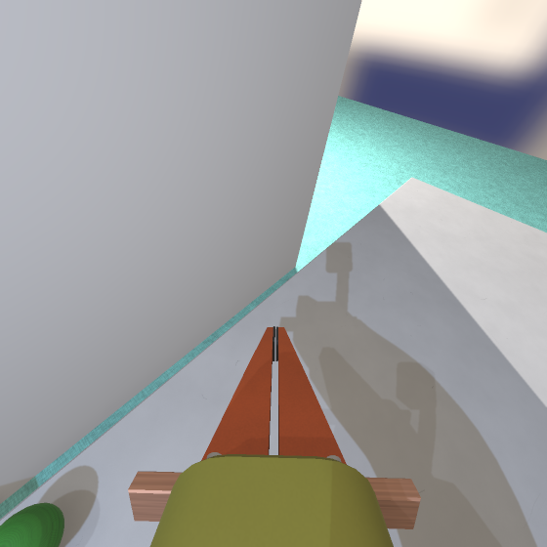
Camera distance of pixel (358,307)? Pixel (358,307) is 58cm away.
58cm
